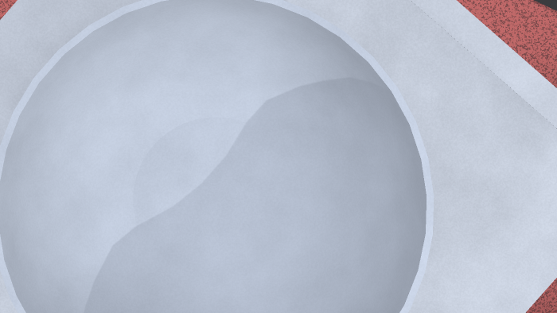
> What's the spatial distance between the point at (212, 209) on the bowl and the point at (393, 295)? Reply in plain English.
I get 9.9 cm.
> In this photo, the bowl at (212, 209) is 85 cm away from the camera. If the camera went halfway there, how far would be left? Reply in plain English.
Going by the figure you gave, it's 42.5 cm.
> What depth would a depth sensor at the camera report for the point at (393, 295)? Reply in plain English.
The depth is 80.2 cm.
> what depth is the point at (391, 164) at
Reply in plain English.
The camera is 81.5 cm from the point at (391, 164).
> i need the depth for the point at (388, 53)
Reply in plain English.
That's 85.2 cm.
